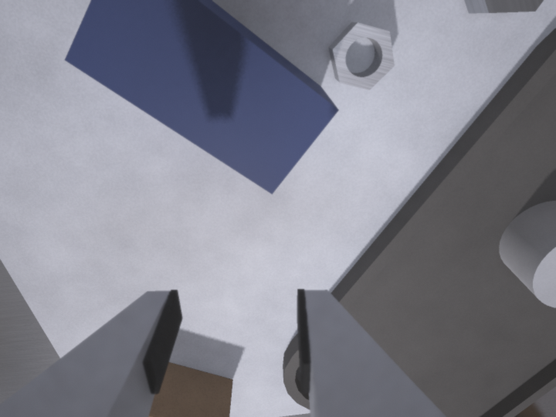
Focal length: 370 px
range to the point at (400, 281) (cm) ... 17.9
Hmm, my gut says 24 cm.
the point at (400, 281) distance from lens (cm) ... 17.9
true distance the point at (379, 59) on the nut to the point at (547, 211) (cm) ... 9.8
